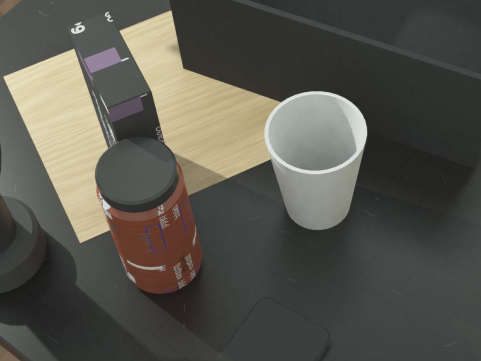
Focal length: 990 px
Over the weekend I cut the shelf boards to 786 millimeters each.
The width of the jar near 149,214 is 64 millimeters.
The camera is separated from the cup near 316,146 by 859 millimeters.
